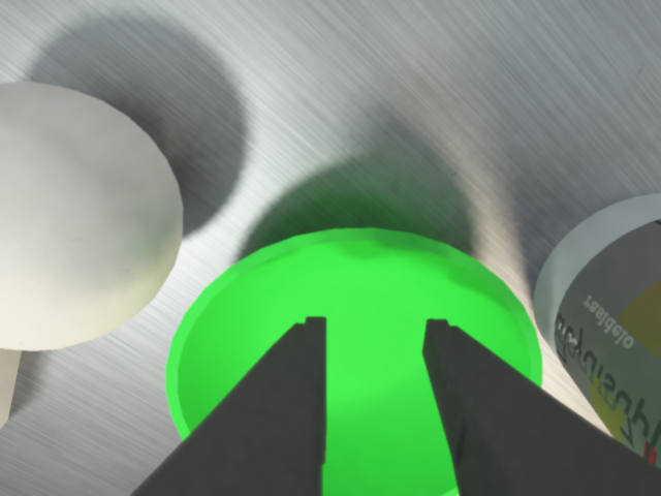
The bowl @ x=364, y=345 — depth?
Roughly 0.147 m
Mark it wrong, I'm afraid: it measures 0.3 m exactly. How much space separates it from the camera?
0.3 m
